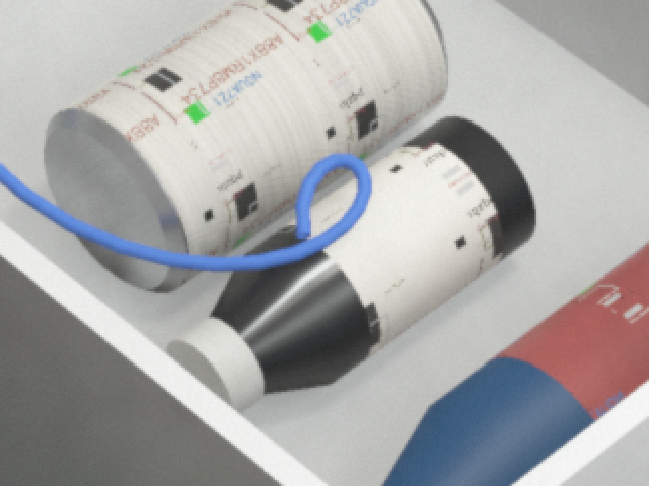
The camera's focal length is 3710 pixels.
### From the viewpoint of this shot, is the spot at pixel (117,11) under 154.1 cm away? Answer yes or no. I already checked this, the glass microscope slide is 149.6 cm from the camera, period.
yes

